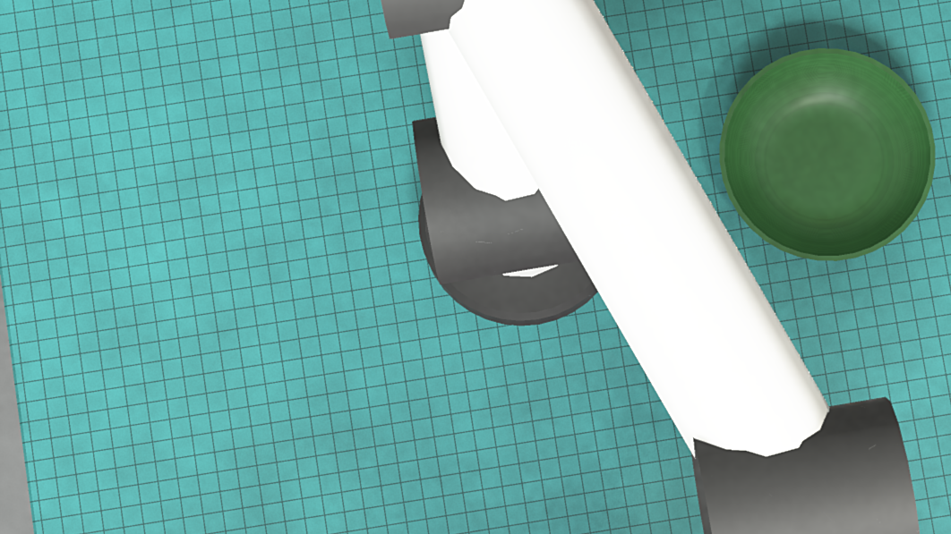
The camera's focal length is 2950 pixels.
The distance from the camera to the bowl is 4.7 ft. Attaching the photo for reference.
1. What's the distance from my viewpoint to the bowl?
4.7 ft.
